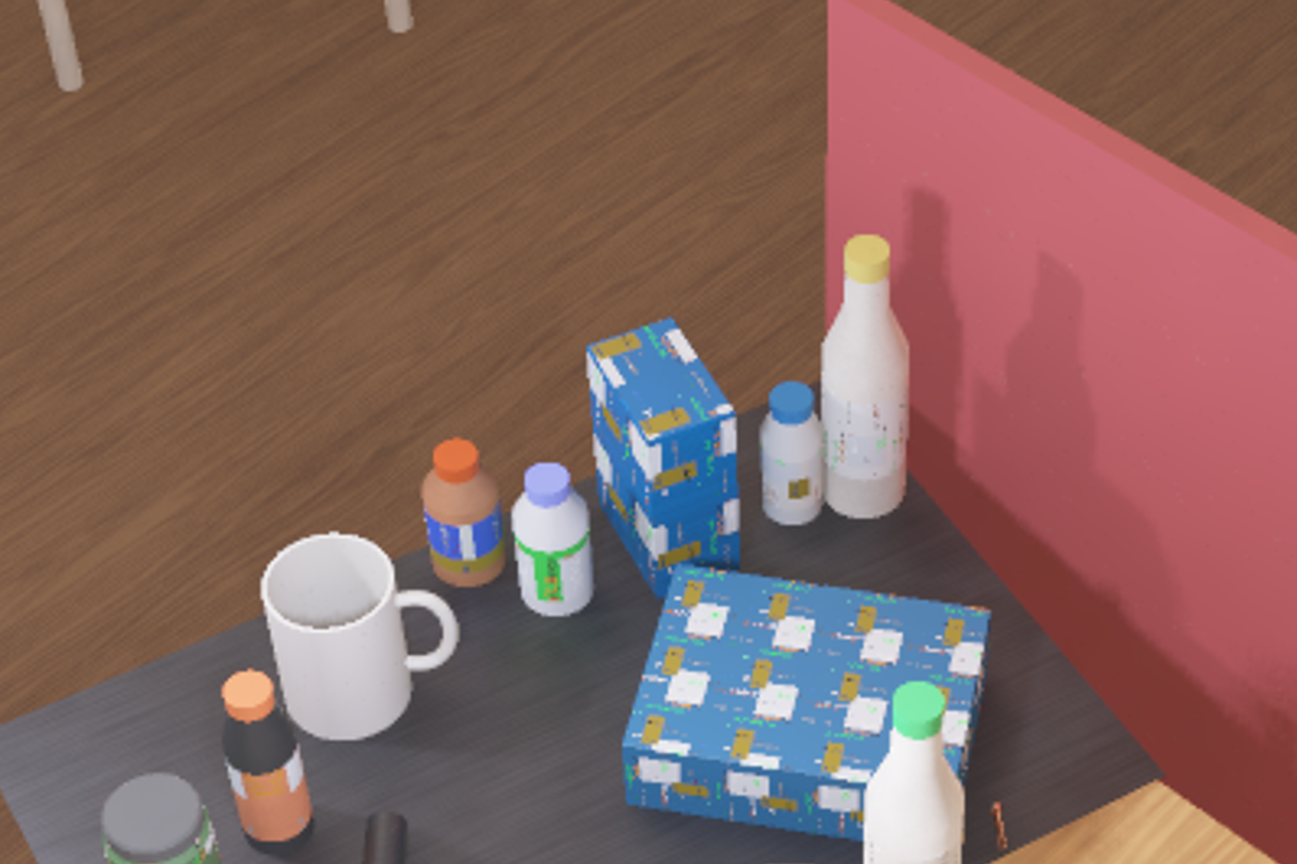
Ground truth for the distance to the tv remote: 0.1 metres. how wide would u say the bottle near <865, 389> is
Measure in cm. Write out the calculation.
Distance ≈ 202.3 cm
Edges: (822, 376), (907, 376)
Size in pixels = 907 - 822 = 85 px
Focal length ≈ 2960 px
True size = distance * size in pixels / focal length = 202.3 * 85 / 2960 = 5.8 cm
